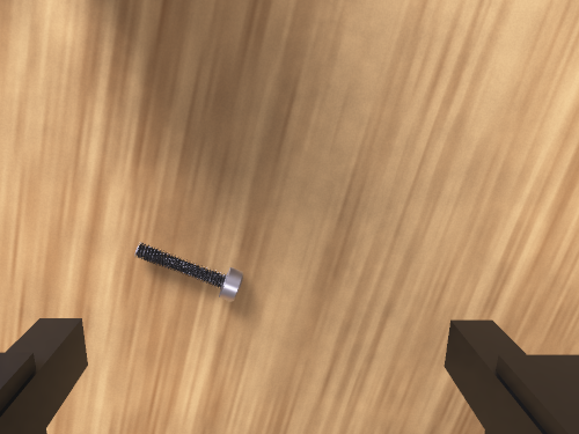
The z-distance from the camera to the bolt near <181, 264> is 20.7 cm.
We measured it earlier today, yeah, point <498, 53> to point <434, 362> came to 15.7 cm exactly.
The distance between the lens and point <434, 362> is 25.1 cm.
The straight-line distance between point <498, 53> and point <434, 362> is 15.7 cm.
